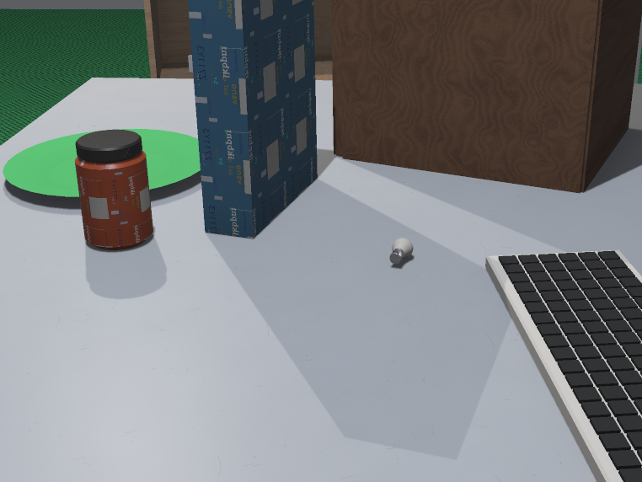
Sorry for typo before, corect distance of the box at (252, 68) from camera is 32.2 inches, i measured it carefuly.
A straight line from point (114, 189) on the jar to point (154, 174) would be 7.9 inches long.
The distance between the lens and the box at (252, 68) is 32.2 inches.
